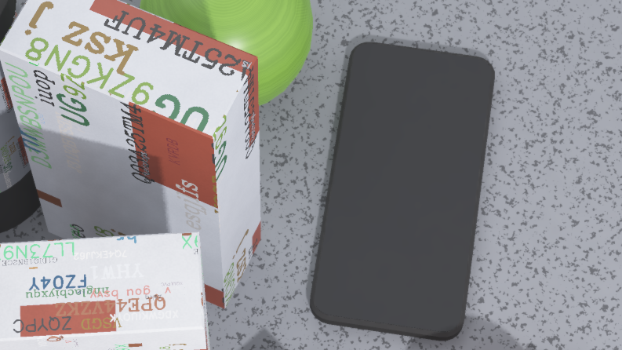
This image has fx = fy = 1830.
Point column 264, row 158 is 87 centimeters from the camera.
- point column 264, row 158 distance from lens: 87 centimeters
